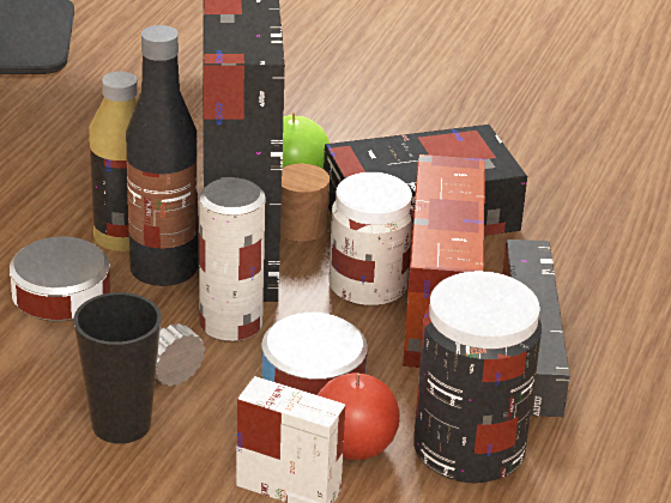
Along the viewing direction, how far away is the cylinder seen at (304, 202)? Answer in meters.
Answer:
1.55 m
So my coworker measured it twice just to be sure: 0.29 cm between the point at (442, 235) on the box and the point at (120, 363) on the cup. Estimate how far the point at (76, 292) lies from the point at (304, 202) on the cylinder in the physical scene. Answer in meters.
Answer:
0.23 m
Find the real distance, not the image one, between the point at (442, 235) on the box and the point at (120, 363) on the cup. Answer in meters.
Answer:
About 0.29 m, going by the photo. Is 0.29 cm a typo?
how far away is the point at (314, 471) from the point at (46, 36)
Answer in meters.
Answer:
0.78 m
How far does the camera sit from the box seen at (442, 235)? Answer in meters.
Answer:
1.41 m
